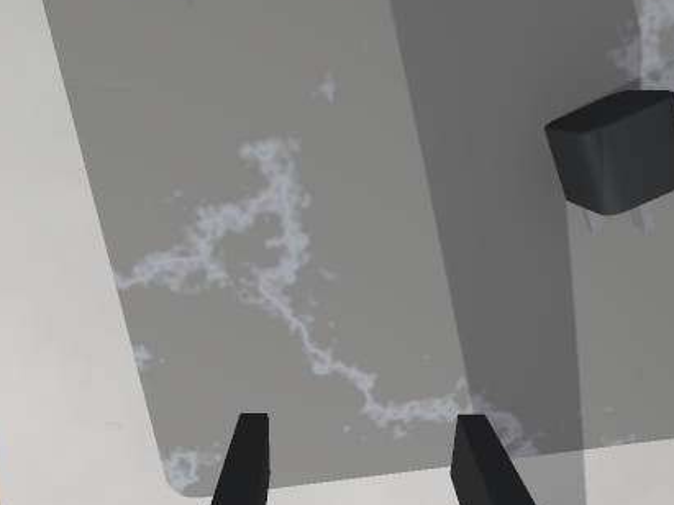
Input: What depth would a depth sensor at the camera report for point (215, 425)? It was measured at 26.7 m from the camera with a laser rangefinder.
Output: 26.7 m can't be right. It looks like about 26.7 cm.
